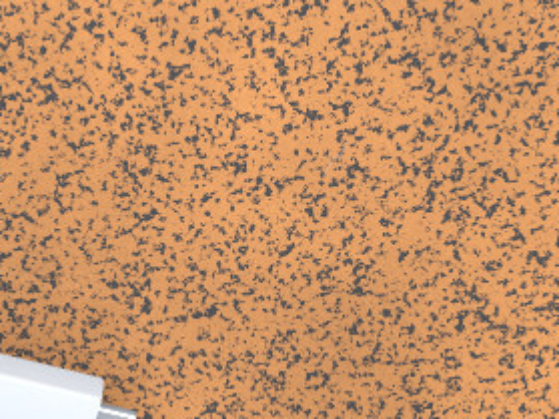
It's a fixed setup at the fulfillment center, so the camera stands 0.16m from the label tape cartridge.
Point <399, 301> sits 0.171m from the camera.
